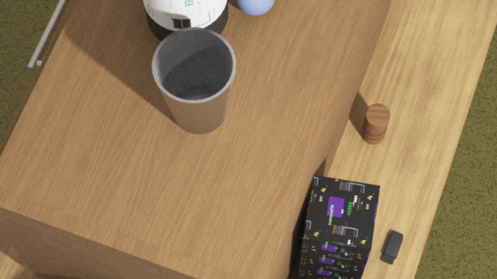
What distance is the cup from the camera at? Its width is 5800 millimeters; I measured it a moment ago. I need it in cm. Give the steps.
5800 millimeters can't be right, so I'll go by the picture.
Actual span ≈ 7.8 cm
Edge pixels: (163, 96), (235, 60)
Span in pixels = √((235 − 163)² + (96 − 60)²) = 80 px
Focal length ≈ 1100 px
Distance = focal length × actual span / span in pixels = 1100 × 7.8 / 80 = 107.2 cm
